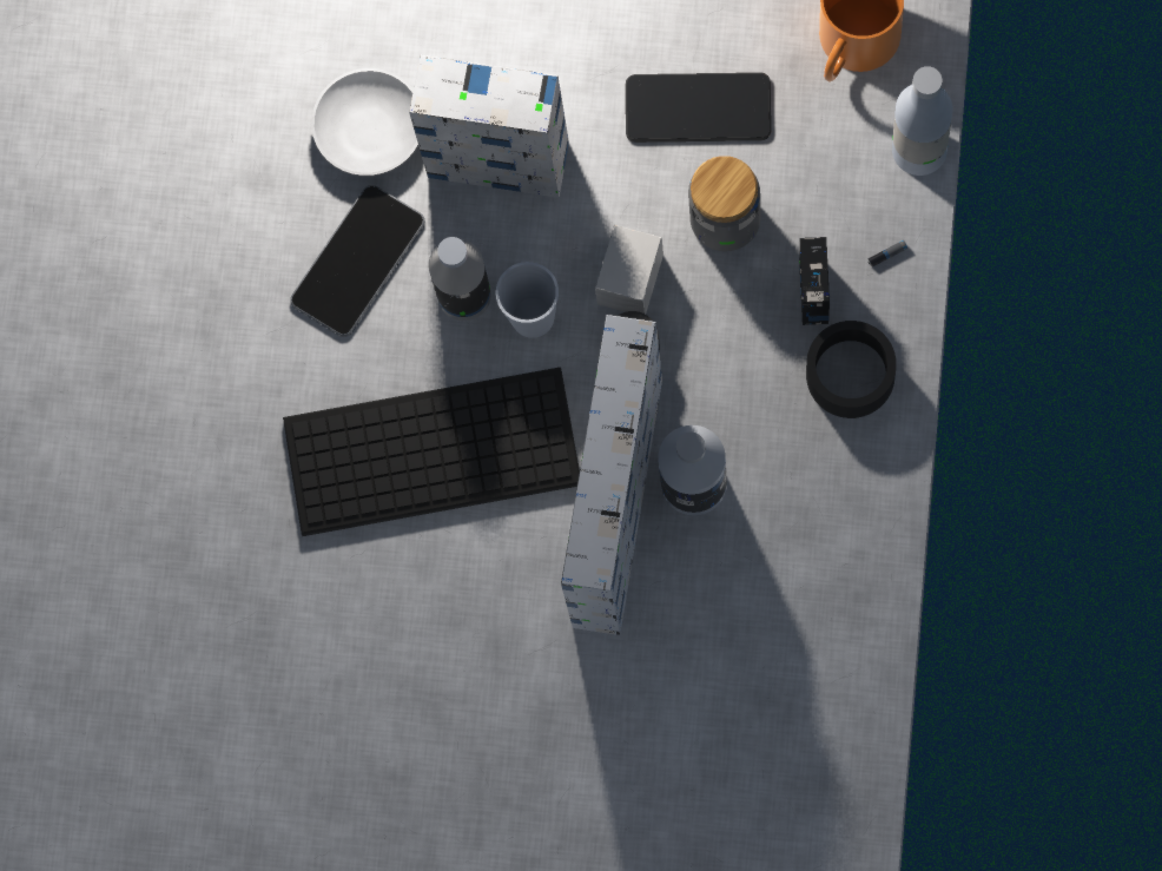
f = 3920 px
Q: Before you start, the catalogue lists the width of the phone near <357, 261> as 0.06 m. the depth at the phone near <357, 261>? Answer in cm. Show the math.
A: True span ~ 6.0 cm, as given
Endpoints: (329, 241), (386, 280)
Span in the image = sqrt((386 - 329)**2 + (280 - 241)**2) = 69 px
Depth = focal length * true span / span in the image = 3920 * 6.0 / 69 = 340.9 cm
